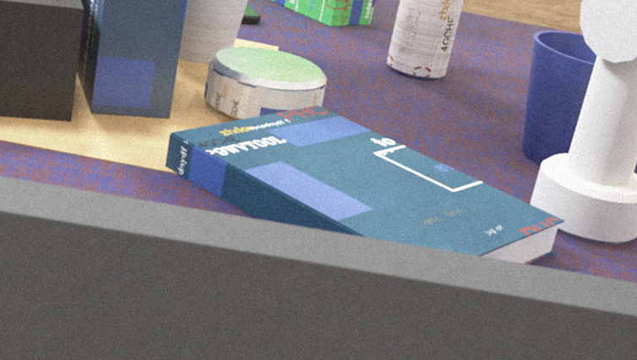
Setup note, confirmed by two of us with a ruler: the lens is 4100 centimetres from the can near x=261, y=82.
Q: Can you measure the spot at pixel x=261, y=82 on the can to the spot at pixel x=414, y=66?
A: Approximately 23.2 centimetres.
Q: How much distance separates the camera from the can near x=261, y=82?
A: Roughly 74.8 centimetres. The 4100 centimetres figure must have the wrong number or unit.
